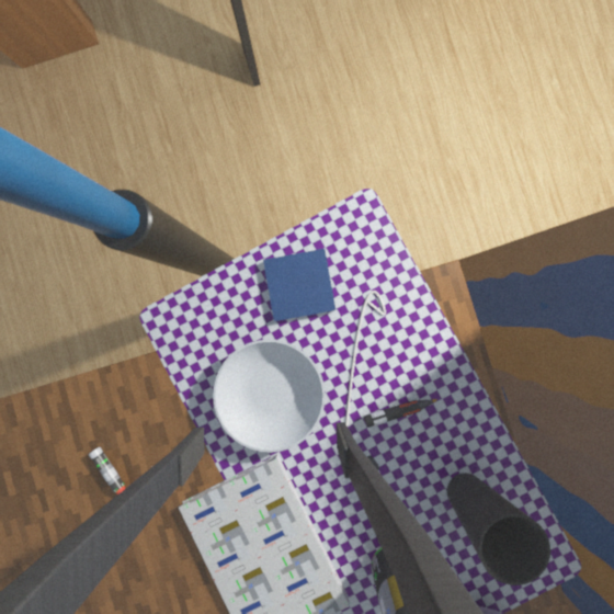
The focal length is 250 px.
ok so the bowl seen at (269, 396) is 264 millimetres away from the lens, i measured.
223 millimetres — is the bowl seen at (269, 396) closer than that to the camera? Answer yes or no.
No.
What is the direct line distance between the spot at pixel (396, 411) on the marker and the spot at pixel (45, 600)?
254 millimetres.
